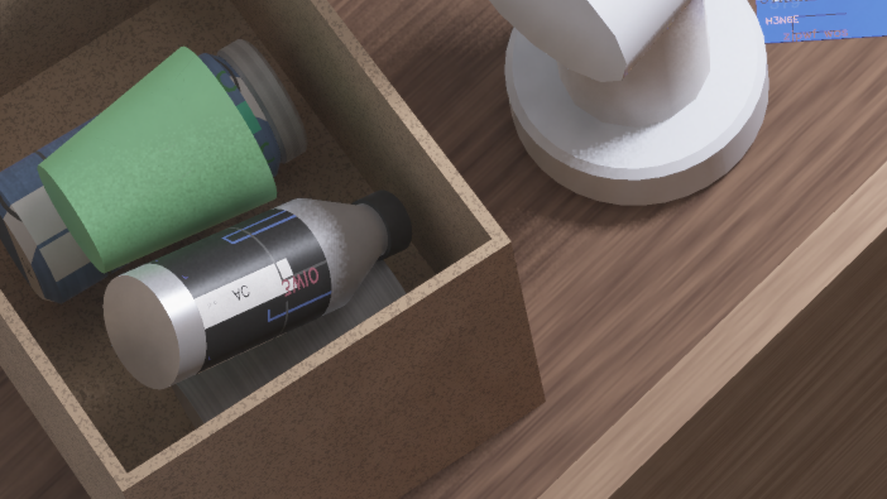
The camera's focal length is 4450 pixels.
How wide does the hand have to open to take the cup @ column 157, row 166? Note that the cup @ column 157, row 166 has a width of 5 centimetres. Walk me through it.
Real size: about 5.0 cm, as given
There's nothing to calculate: the width is 5.0 cm.
